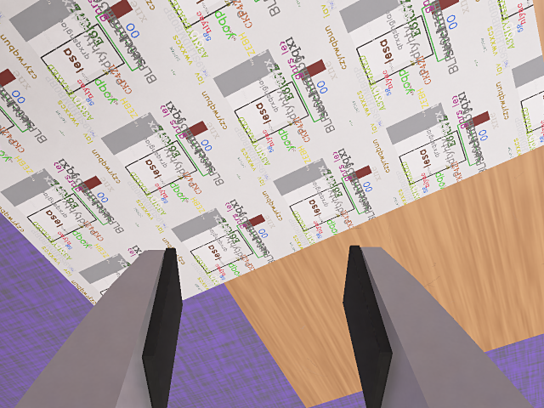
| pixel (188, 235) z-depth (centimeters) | 30 |
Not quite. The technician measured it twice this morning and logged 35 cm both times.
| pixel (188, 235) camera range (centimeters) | 35 |
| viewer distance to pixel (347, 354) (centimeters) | 44 |
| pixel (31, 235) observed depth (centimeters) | 34 |
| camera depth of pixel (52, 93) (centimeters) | 29 |
